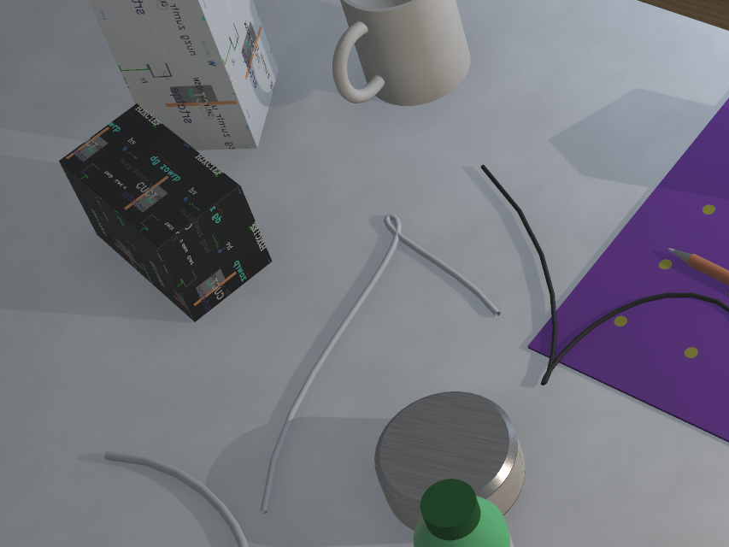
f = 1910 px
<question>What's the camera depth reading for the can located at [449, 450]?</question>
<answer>1105 millimetres</answer>
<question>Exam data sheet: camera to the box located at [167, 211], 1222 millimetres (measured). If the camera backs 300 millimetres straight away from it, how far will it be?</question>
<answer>1522 millimetres</answer>
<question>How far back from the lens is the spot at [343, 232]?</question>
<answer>1282 millimetres</answer>
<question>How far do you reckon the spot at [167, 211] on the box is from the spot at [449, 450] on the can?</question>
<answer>255 millimetres</answer>
